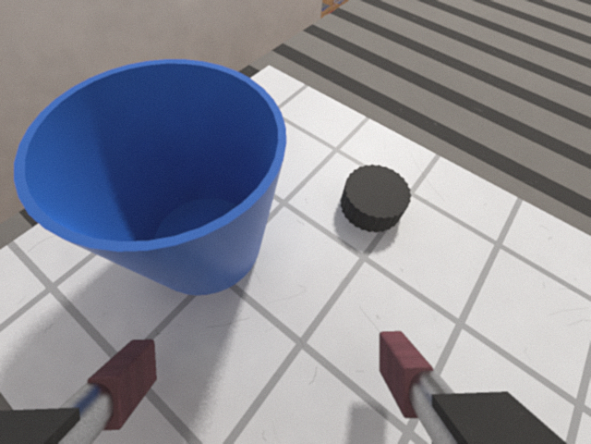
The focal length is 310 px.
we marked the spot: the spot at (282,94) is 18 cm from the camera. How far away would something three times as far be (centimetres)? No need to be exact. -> 54 cm
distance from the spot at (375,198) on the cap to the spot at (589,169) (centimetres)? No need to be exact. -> ~13 cm
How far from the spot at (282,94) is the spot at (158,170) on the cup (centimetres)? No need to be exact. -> ~9 cm
